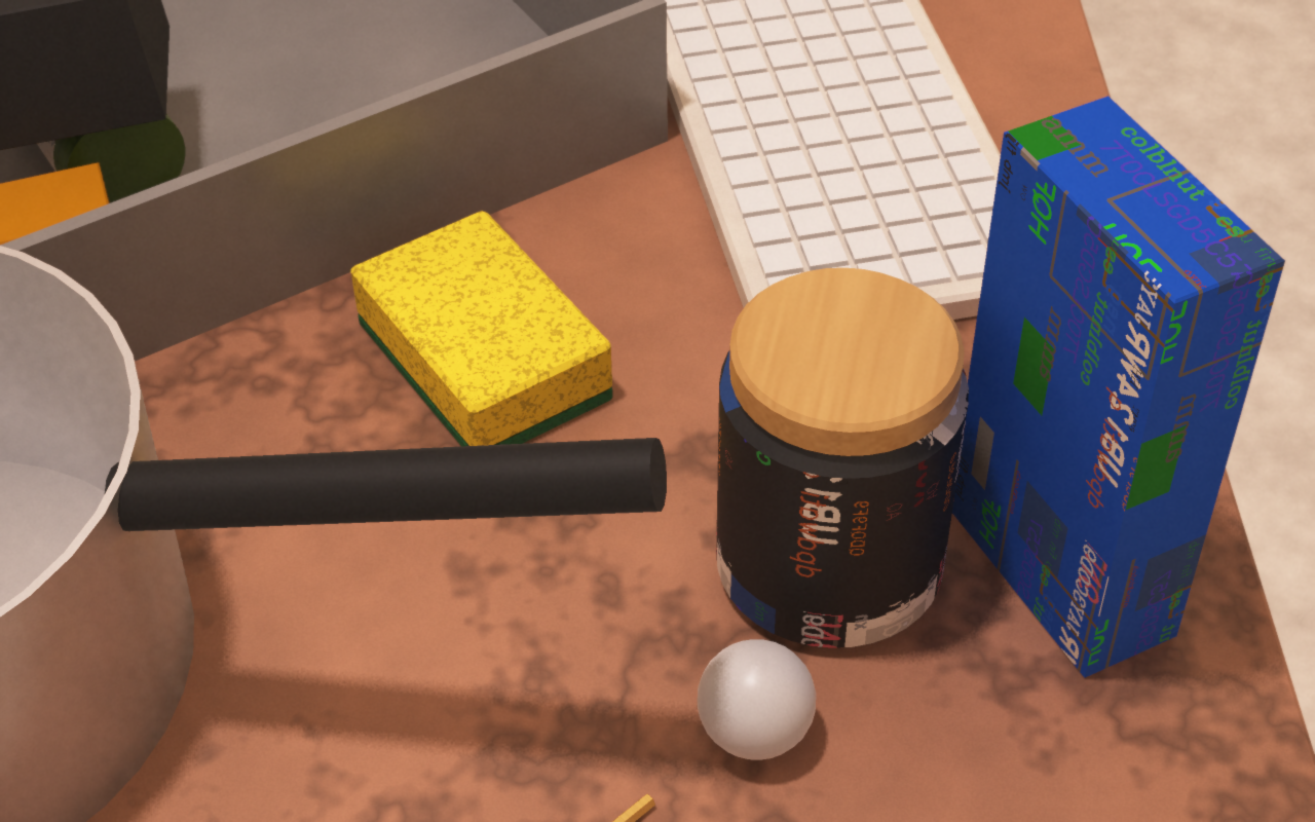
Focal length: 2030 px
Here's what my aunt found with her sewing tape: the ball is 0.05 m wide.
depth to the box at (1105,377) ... 0.81 m
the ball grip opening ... 0.05 m
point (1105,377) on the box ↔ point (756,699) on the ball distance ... 0.2 m
